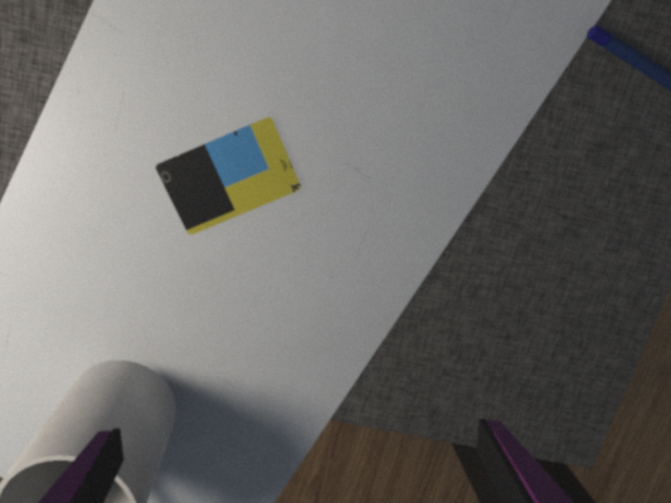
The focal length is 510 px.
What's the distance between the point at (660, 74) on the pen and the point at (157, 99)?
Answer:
33.1 cm.
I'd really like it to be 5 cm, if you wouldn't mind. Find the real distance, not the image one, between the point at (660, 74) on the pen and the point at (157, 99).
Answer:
33.1 cm.
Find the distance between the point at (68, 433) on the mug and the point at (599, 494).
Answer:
137.3 cm.
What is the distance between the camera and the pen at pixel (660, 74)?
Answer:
34.5 cm.
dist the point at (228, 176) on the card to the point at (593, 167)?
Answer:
25.6 cm.
